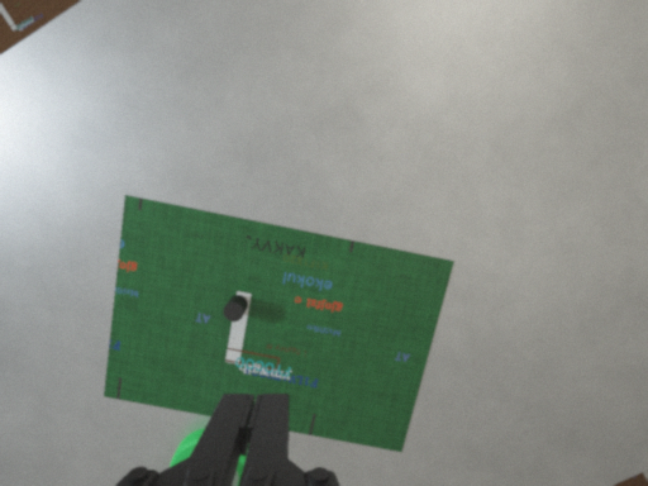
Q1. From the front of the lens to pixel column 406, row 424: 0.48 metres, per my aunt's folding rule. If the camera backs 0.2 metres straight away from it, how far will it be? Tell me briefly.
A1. It works out to 0.68 metres.

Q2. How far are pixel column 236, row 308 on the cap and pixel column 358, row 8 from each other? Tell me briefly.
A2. I get 0.296 metres.

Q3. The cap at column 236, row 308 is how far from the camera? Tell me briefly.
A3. Depth: 0.429 metres.

